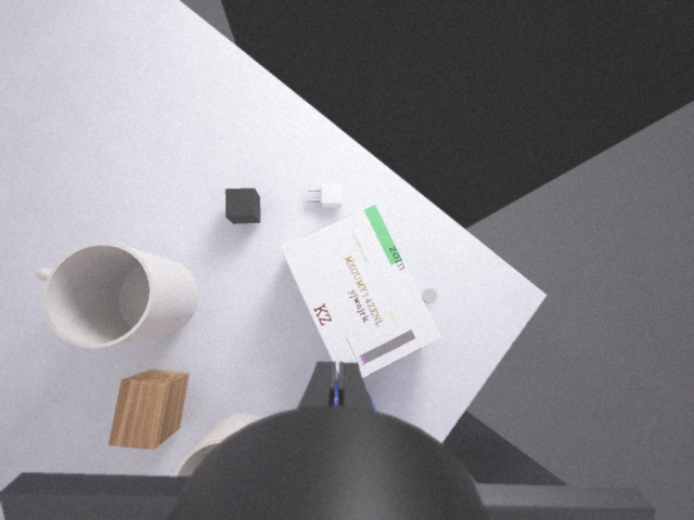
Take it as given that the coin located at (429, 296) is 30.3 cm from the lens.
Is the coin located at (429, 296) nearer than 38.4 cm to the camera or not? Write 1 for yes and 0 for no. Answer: 1
